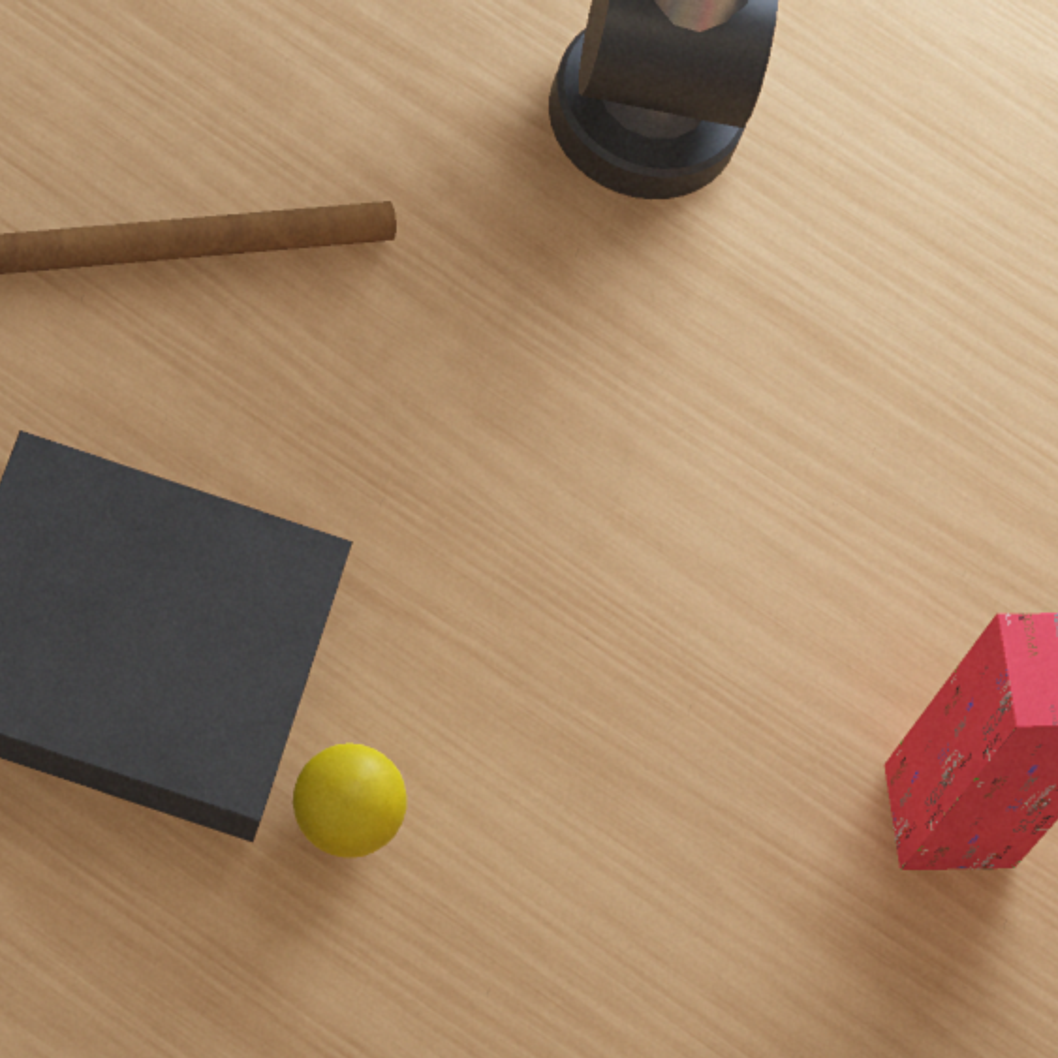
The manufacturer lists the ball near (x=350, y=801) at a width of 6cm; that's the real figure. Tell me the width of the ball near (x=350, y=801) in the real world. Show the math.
Real span = 6.0 cm (as stated)
No estimate is needed, so the answer is 6.0 cm.
